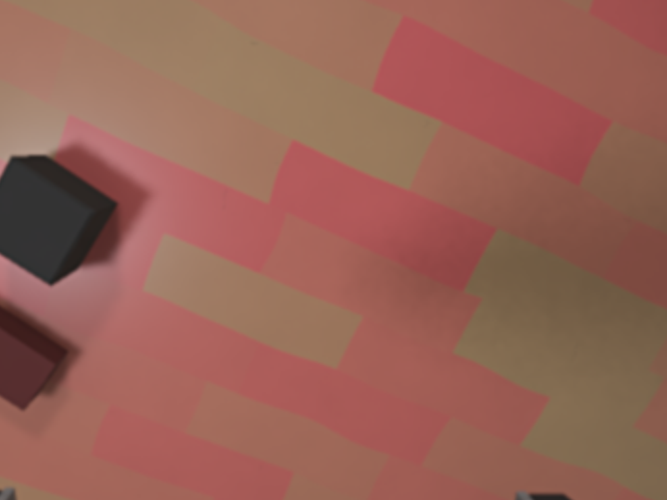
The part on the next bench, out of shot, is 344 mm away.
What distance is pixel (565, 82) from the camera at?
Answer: About 270 mm.
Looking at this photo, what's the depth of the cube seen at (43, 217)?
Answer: About 217 mm.
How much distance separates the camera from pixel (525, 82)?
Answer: About 268 mm.
